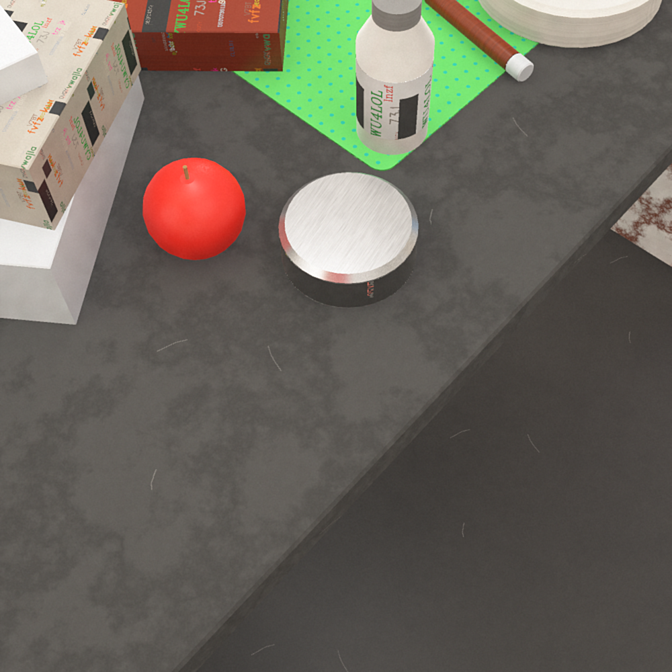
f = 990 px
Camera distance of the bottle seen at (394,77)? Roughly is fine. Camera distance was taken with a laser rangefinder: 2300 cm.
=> That 2300 cm doesn't fit this picture. I'd estimate 61 cm.
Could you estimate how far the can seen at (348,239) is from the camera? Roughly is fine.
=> about 59 cm
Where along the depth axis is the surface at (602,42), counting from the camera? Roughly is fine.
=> about 71 cm
